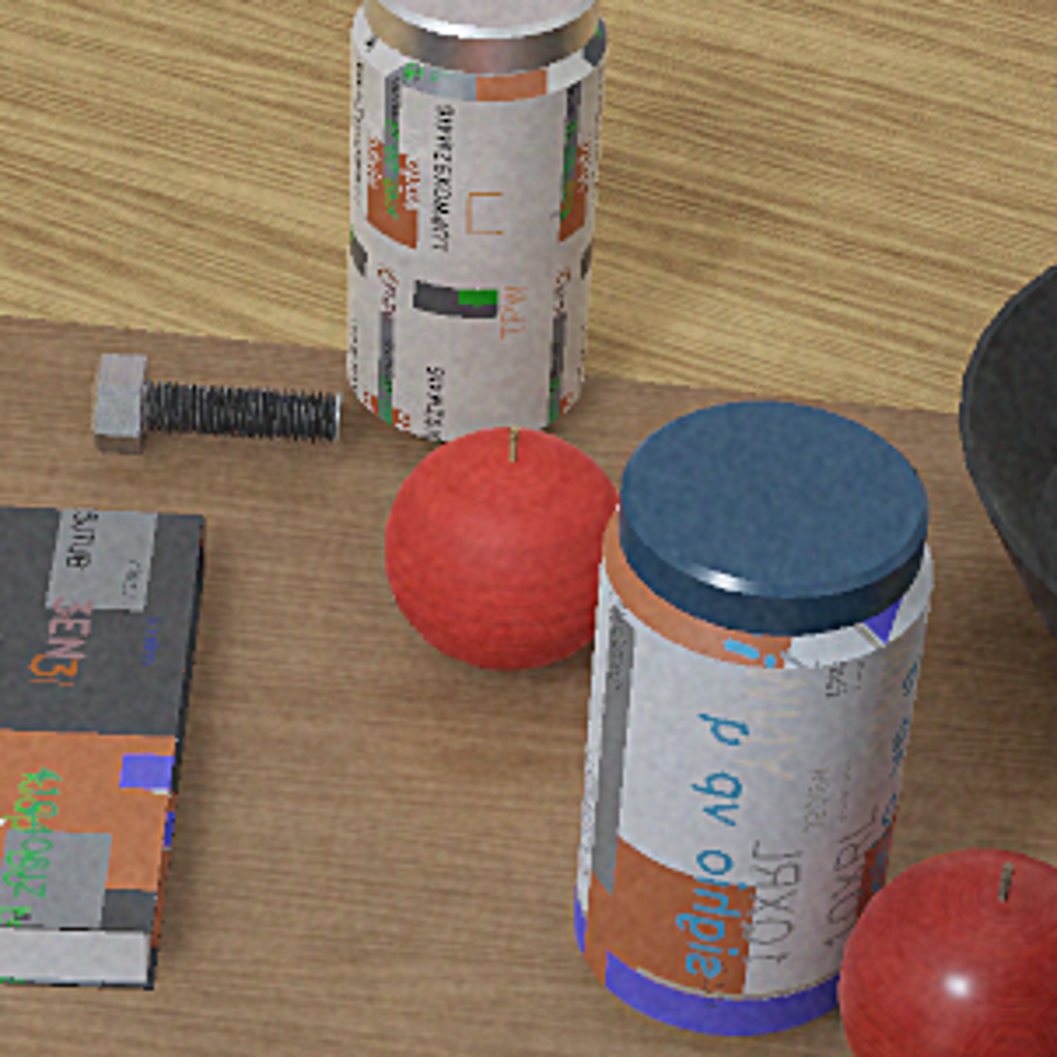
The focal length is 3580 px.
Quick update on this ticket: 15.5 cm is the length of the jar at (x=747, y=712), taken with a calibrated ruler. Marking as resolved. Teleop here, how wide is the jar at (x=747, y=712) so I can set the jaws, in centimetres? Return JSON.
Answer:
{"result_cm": 7.2}
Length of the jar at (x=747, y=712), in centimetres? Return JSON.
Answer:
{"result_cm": 15.5}
